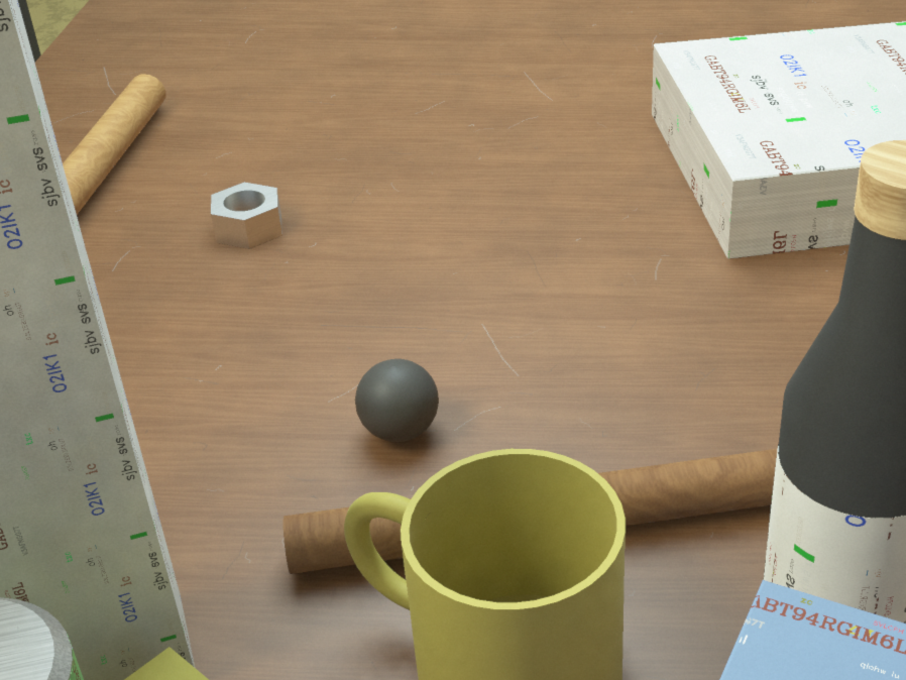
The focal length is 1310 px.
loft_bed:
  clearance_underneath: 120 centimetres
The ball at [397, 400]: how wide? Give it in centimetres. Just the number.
3.9
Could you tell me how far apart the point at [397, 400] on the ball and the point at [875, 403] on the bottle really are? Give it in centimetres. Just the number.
26.7
